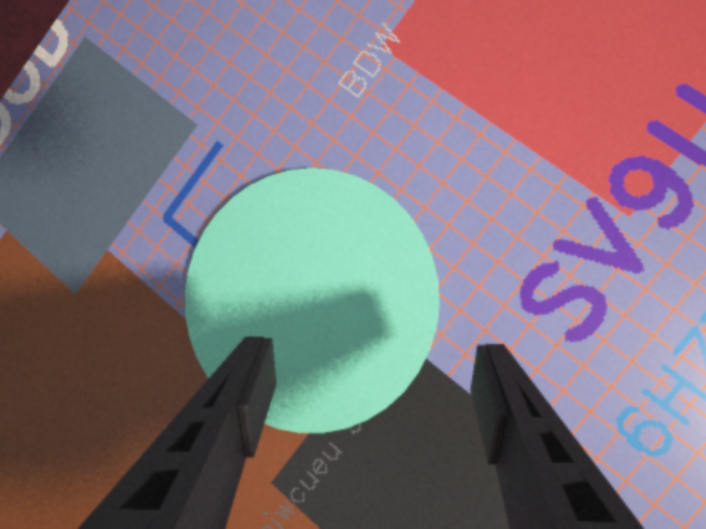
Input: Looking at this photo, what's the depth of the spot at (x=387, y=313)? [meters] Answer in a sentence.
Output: The camera is 0.15m from the spot at (x=387, y=313).
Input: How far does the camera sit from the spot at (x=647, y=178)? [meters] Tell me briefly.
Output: Roughly 0.138m from the viewpoint.
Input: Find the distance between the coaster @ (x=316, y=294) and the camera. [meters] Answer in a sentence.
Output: I'd say 0.156m.
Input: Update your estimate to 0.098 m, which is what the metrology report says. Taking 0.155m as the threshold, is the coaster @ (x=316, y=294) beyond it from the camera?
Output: No
